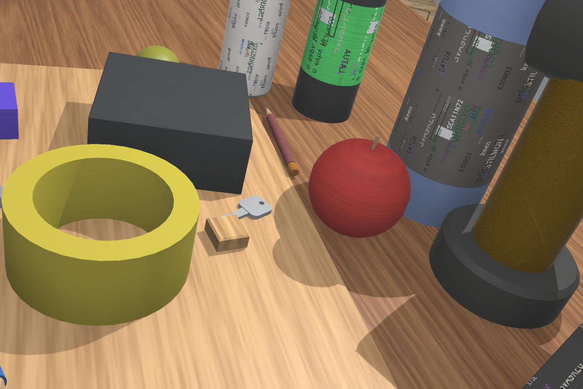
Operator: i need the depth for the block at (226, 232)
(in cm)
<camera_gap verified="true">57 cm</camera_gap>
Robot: 57 cm
